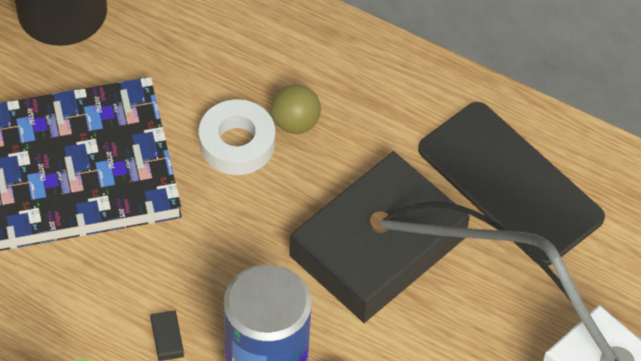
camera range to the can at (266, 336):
1.54m
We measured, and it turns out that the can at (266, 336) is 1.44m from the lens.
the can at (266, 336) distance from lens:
1.44m
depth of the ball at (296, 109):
1.64m
